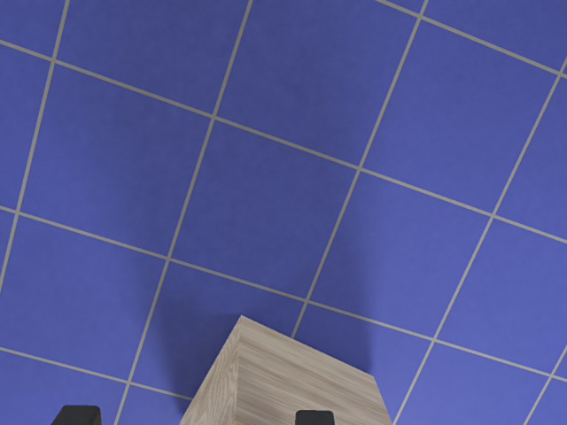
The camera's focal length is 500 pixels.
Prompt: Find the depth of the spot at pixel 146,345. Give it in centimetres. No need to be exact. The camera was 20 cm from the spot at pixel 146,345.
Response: 20 cm

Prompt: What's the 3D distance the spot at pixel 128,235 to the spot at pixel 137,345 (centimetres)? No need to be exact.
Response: 5 cm

